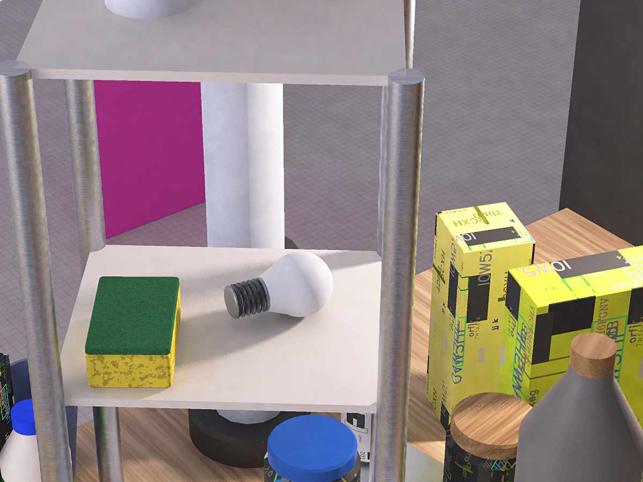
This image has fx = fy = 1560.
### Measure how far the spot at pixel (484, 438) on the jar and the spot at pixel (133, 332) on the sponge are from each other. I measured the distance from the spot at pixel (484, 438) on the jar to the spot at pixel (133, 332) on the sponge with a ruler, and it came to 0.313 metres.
Going straight from the spot at pixel (484, 438) on the jar to the spot at pixel (133, 332) on the sponge covers 0.313 metres.

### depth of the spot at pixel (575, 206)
The camera sees the spot at pixel (575, 206) at a depth of 1.802 metres.

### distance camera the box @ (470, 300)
The range from the camera to the box @ (470, 300) is 1.376 metres.

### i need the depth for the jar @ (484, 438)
Relative to the camera, the jar @ (484, 438) sits at a depth of 1.239 metres.

